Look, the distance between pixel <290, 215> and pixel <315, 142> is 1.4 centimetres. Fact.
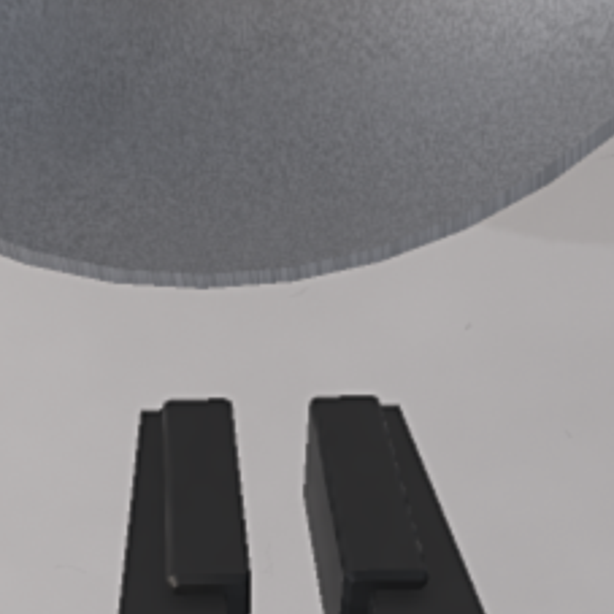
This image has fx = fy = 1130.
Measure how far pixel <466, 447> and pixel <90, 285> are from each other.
Approx. 9.8 centimetres.

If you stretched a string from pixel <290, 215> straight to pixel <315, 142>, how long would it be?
1.4 centimetres.

